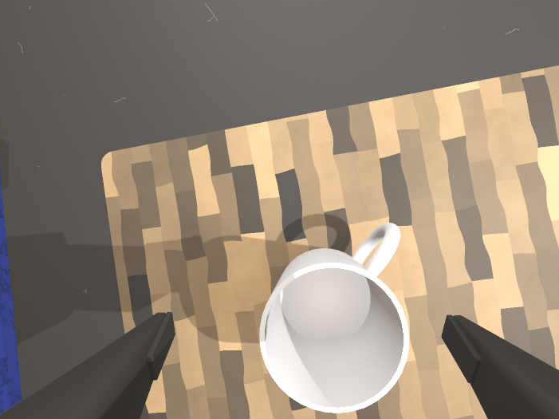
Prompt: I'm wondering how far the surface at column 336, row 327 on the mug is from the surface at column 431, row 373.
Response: Roughly 8.9 cm.

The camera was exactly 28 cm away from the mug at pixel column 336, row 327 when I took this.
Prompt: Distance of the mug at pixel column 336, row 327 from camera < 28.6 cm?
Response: Yep.

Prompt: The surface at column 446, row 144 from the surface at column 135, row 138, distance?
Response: Roughly 27.3 cm.

